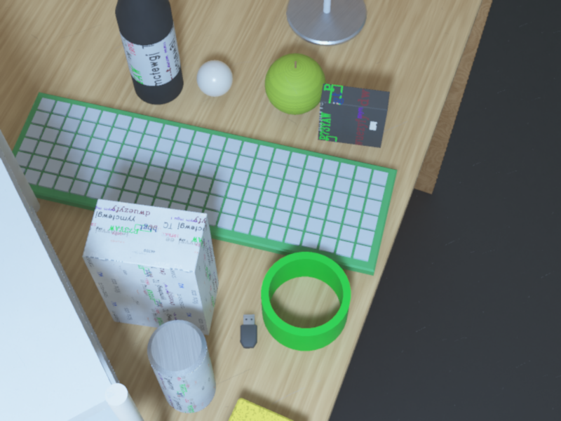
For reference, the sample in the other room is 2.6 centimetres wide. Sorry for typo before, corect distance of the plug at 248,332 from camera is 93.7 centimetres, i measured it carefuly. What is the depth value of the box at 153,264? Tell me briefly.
Depth: 79.8 centimetres.
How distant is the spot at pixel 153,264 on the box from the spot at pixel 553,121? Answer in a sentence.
I get 123.8 centimetres.
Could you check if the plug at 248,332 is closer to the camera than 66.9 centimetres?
No.
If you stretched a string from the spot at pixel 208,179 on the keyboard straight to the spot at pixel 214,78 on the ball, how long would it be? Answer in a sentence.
I get 12.5 centimetres.
